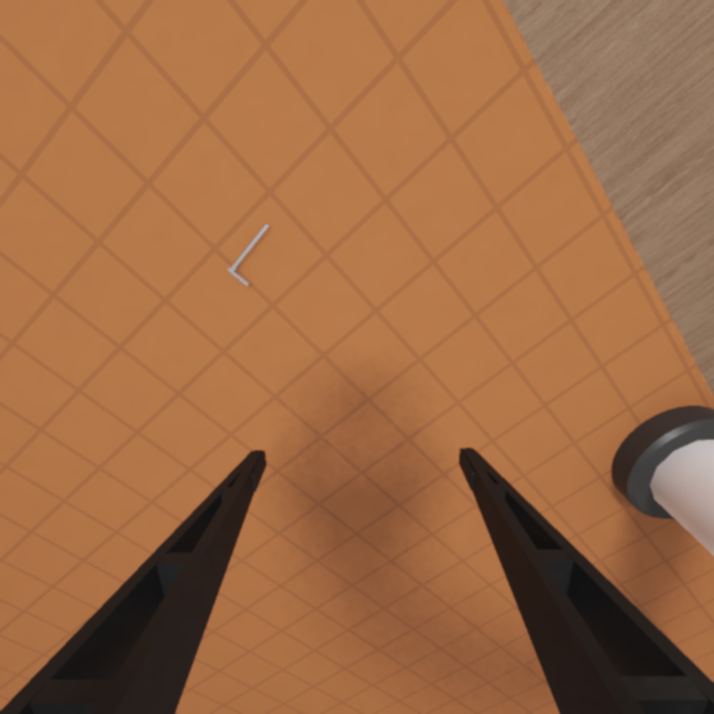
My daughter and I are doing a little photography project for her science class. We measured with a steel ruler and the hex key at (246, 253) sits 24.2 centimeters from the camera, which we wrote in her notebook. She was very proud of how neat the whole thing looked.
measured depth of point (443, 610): 40.5 centimeters
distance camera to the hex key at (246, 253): 24.2 centimeters
